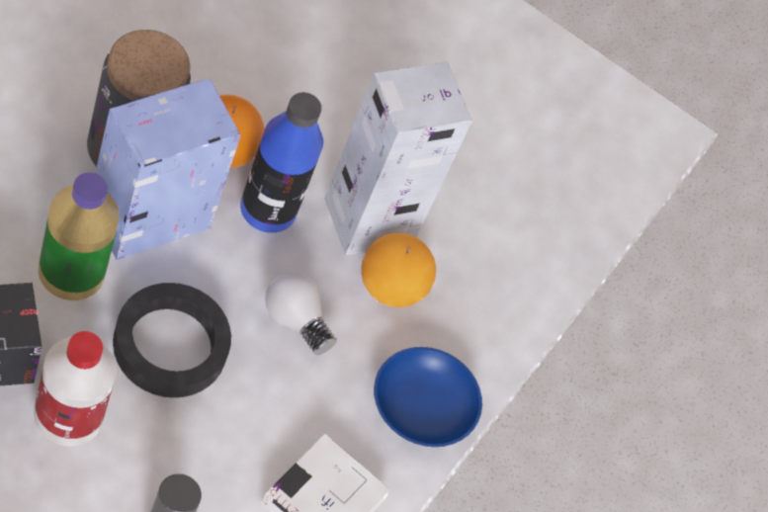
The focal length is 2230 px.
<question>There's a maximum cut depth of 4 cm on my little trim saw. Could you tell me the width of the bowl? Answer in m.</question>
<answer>0.1</answer>
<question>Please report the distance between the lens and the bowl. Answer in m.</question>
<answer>2.06</answer>
